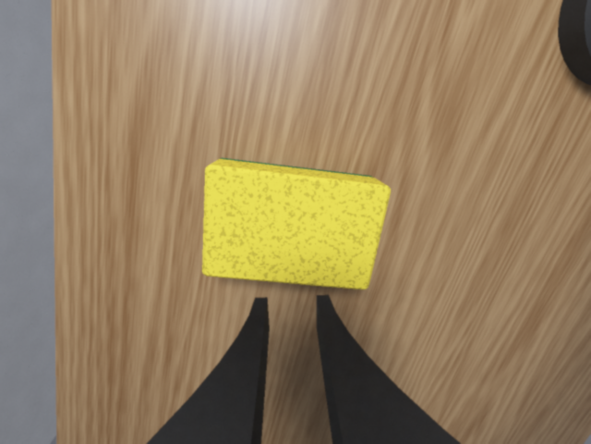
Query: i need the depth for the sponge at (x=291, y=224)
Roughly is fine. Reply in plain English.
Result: Its depth is about 0.18 m.
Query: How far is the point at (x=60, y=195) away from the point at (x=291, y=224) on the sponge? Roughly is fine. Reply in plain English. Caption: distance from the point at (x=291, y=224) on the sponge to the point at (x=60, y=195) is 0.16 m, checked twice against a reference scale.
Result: Based on your figure, 0.16 m.
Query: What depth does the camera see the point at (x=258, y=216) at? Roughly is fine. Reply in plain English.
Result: It's 0.17 m away.
